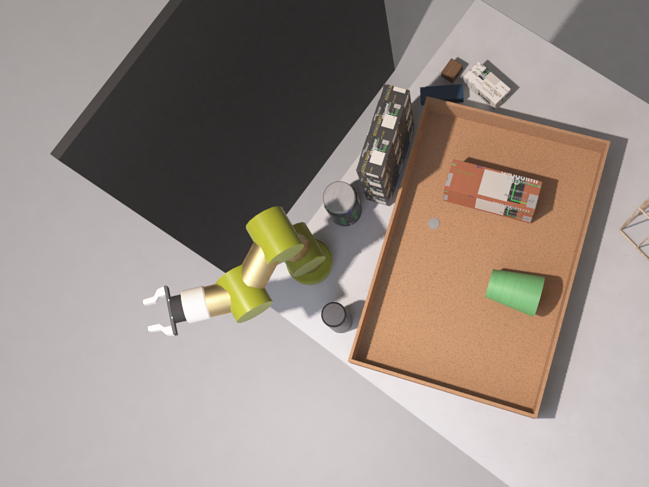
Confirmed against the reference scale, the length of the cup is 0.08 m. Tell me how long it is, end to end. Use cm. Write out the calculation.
Physical size = 8.0 cm (your figure)
There's nothing to calculate: the length is 8.0 cm.
